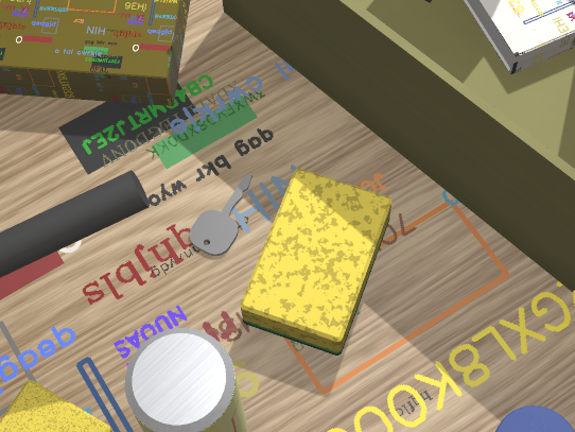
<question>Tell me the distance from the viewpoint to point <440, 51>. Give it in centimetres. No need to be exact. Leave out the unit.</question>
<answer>79</answer>
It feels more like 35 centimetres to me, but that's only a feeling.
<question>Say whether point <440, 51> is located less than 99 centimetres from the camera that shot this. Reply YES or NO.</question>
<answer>YES</answer>
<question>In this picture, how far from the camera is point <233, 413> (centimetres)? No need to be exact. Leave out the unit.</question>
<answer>59</answer>
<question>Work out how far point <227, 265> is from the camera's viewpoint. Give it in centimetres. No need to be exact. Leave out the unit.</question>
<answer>74</answer>
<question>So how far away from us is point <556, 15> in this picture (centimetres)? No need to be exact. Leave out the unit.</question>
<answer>77</answer>
